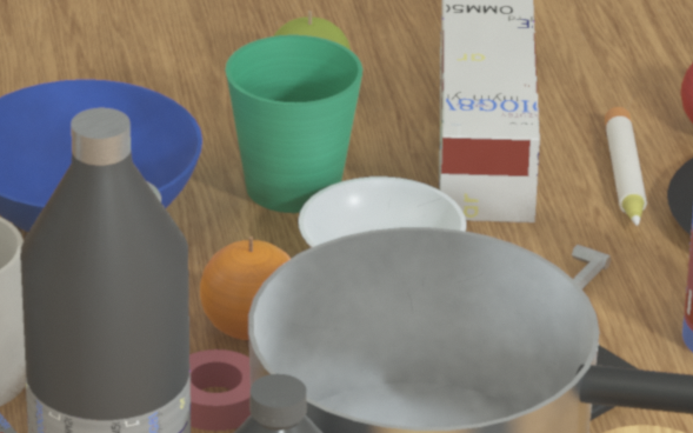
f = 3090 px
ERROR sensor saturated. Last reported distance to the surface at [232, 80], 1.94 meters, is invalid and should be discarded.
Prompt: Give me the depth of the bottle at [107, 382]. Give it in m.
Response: 1.61 meters.

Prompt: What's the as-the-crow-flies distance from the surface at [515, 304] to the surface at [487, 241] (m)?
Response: 0.04 meters.

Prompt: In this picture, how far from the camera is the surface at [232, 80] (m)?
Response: 2.03 meters.

